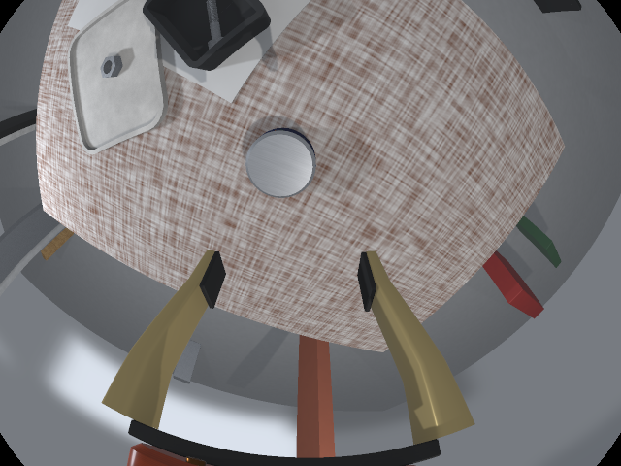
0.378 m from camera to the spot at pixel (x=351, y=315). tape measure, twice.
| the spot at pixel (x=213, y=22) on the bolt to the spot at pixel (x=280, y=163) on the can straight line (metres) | 0.161 |
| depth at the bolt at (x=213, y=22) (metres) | 0.136 |
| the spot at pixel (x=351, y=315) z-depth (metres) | 0.378 |
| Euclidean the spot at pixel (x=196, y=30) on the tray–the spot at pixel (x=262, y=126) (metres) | 0.134 |
